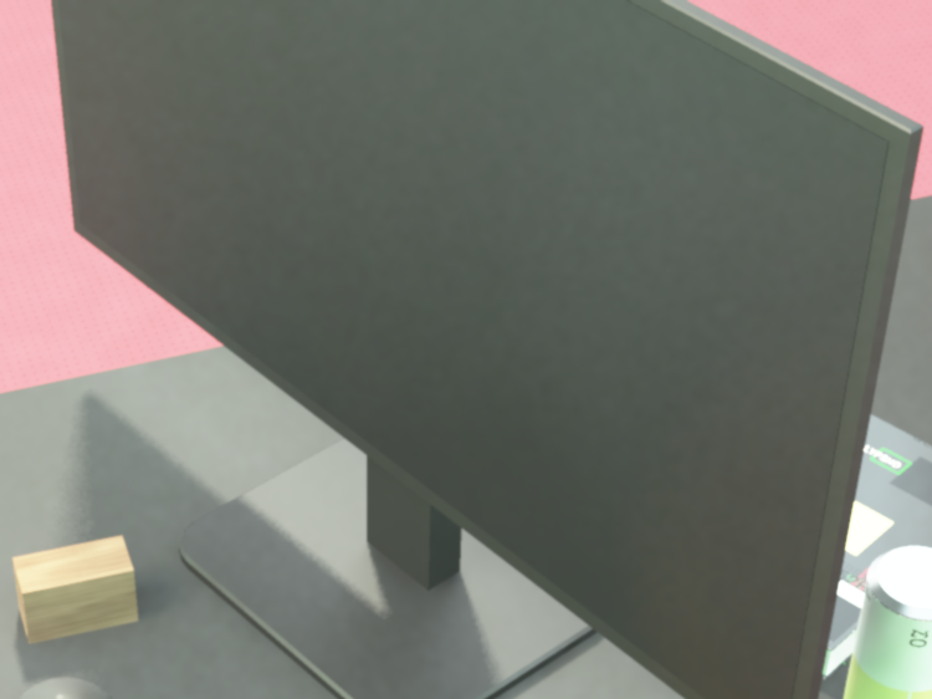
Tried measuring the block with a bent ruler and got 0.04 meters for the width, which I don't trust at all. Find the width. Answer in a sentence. The span of the block from edge to edge is 0.07 meters.
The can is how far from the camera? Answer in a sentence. The depth of the can is 1.2 meters.
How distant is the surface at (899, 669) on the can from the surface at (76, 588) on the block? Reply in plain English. Straight-line distance, the surface at (76, 588) on the block to the surface at (899, 669) on the can: 0.45 meters.
